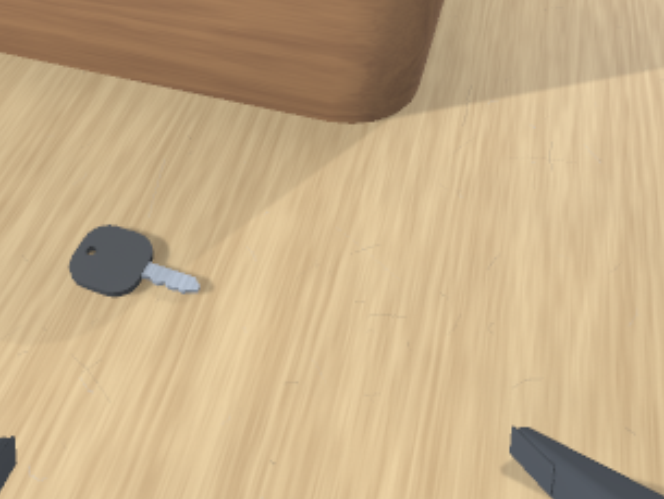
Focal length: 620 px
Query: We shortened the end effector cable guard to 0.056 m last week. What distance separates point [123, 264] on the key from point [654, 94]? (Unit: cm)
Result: 24
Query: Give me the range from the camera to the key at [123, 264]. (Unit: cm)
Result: 21.2
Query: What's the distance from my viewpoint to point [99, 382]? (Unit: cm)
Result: 18.9
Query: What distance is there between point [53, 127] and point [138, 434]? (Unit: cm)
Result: 14.5
